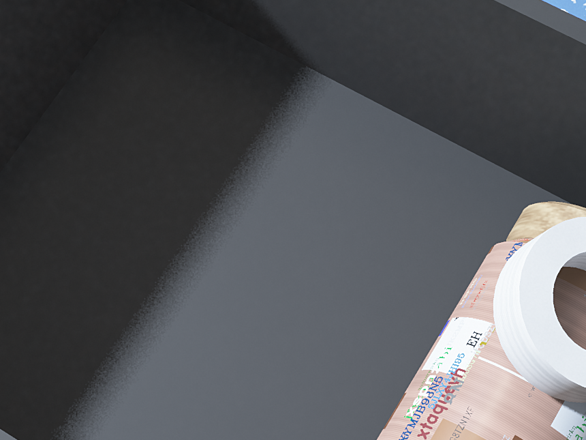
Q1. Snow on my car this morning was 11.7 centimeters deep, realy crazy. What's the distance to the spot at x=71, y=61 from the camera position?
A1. 55.5 centimeters.

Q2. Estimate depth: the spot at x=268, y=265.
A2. That's 52.5 centimeters.

